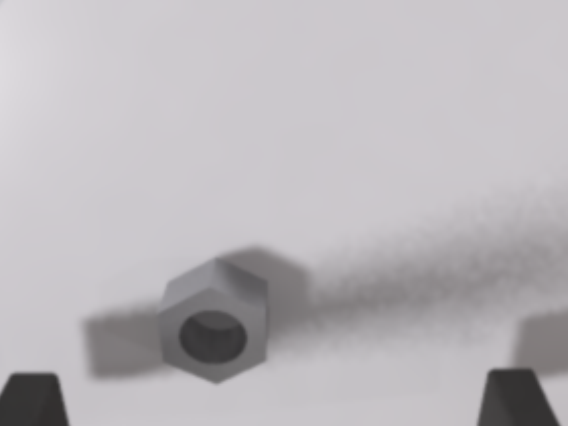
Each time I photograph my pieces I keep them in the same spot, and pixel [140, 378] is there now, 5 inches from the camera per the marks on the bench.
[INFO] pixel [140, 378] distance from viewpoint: 5 inches
